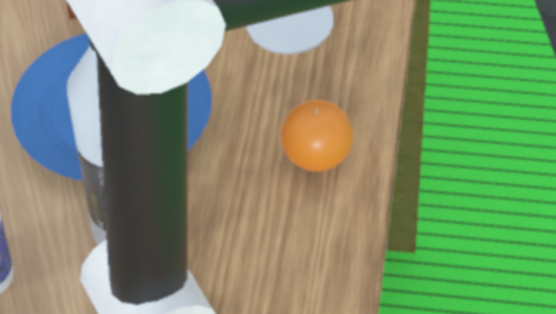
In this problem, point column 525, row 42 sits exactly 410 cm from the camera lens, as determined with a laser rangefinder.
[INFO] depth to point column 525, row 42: 410 cm
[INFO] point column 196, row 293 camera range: 219 cm
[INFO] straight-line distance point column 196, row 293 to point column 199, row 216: 31 cm
